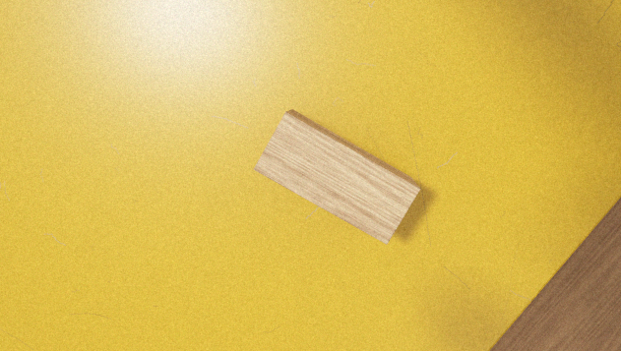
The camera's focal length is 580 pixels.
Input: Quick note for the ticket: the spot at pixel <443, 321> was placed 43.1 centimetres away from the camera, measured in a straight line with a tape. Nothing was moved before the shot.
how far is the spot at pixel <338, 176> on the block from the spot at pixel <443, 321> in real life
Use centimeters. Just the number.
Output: 15.2
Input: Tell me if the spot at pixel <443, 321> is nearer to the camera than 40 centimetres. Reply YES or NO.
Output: NO
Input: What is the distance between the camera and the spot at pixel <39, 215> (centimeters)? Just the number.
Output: 43.6
